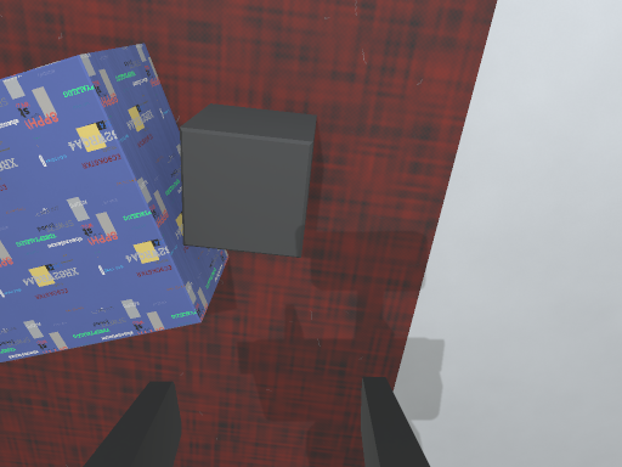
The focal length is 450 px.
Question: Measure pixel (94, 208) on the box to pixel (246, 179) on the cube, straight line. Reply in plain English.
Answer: About 68 mm.

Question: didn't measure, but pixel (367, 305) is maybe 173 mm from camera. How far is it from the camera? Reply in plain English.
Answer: It's roughly 300 mm from the lens.

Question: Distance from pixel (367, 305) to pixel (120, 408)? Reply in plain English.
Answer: Somewhere around 211 mm.

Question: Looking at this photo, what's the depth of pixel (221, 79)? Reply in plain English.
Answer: About 240 mm from the camera.

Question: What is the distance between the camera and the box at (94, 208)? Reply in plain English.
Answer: Maybe 200 mm.

